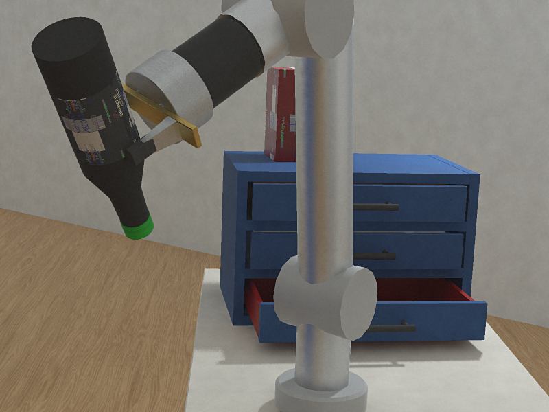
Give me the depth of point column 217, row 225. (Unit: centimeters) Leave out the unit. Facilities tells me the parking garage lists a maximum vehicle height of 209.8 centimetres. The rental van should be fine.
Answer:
488.7
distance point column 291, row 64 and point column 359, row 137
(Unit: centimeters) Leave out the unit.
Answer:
50.6
